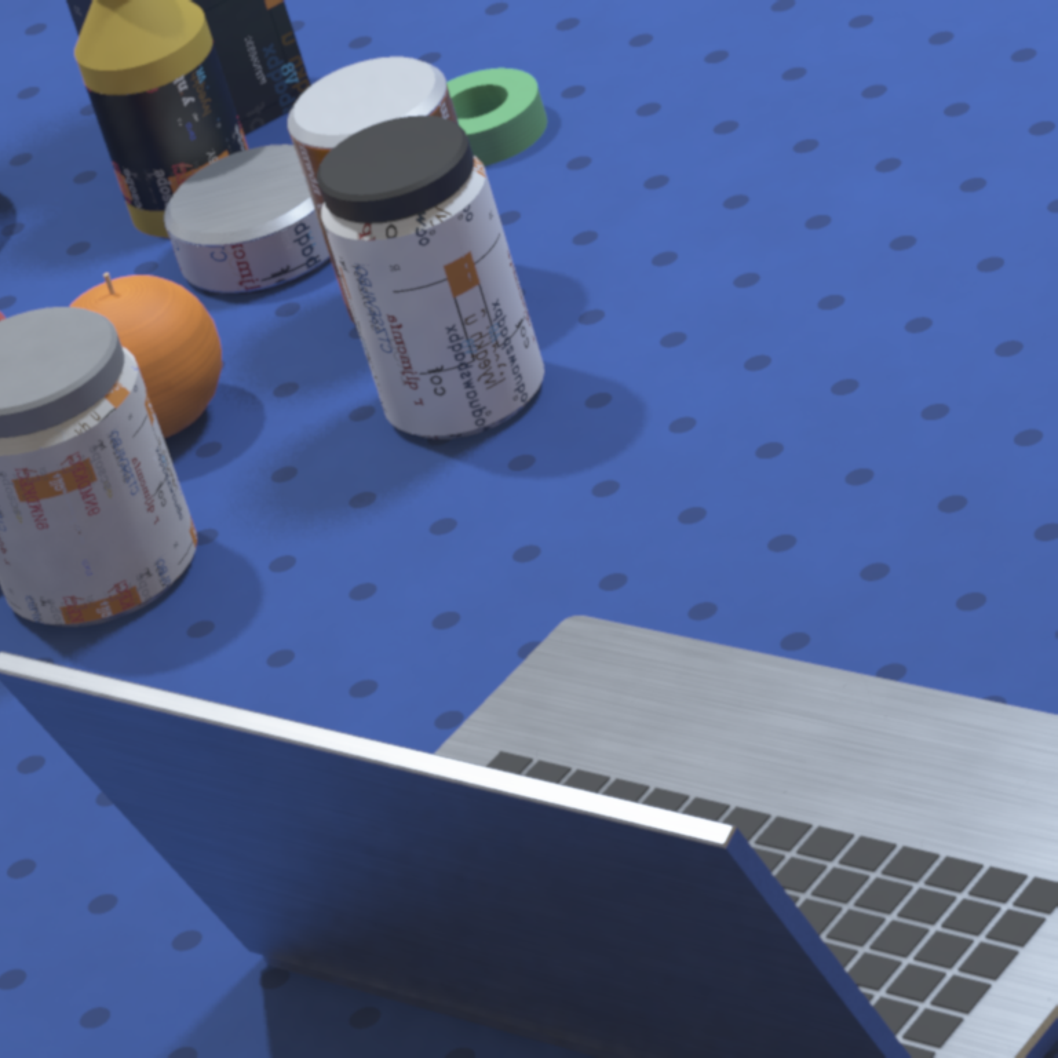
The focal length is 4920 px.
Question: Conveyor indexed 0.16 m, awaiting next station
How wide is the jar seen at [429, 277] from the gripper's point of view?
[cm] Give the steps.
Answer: Depth ≈ 213.2 cm
Opposite edges: (350, 302), (509, 252)
Size in the image = √((509 − 350)² + (302 − 252)²) = 167 px
Physical size = depth × size in the image / focal length = 213.2 × 167 / 4920 = 7.2 cm
